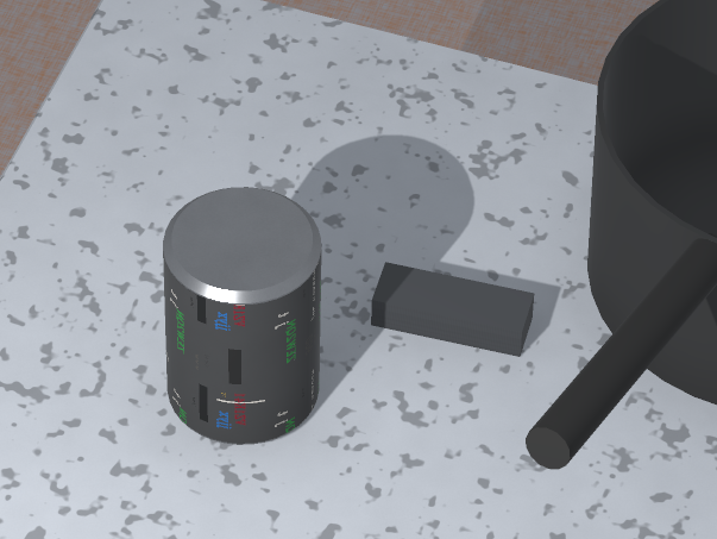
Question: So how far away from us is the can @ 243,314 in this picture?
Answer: 1.7 m

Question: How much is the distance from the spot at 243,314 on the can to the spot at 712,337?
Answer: 0.23 m

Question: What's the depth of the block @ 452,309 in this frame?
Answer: 1.81 m

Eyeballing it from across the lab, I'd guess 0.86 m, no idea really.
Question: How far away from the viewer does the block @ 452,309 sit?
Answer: 1.81 m

